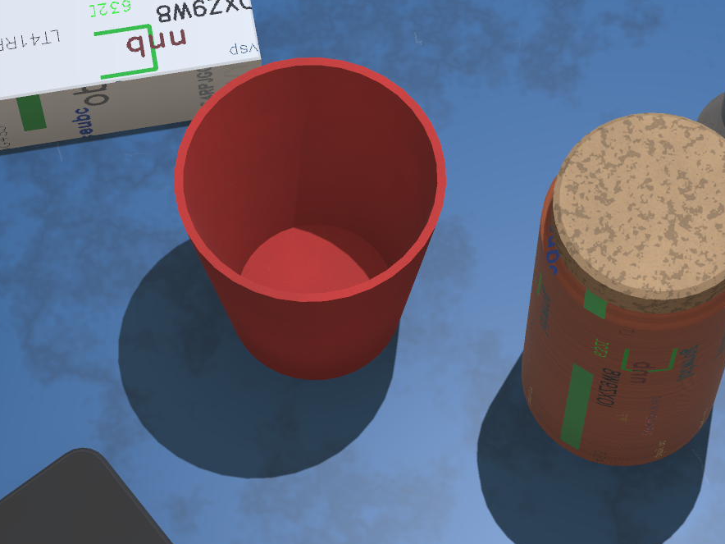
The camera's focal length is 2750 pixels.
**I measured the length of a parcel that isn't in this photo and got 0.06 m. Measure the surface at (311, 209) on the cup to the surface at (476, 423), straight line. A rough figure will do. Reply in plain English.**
That's roughly 0.1 m.

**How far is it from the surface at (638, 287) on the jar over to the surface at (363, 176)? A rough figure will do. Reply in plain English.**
The distance is about 0.16 m.

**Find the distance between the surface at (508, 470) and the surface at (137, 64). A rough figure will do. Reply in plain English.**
0.2 m

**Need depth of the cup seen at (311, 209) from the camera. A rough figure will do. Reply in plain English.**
About 1.02 m from the camera.

